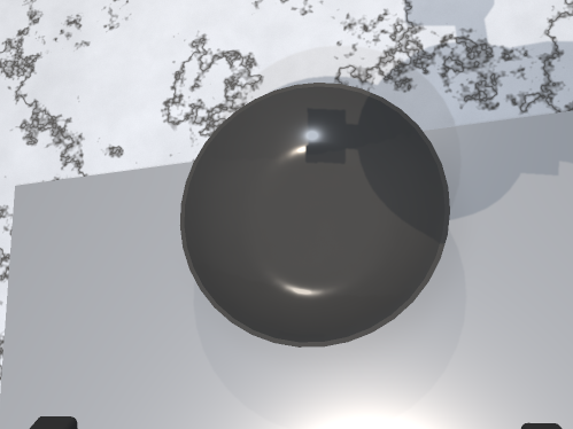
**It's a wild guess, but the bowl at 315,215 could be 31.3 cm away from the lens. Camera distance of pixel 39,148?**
43.4 cm

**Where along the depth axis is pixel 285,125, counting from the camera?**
36.7 cm

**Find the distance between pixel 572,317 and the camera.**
31.5 cm

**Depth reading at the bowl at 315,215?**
36.3 cm

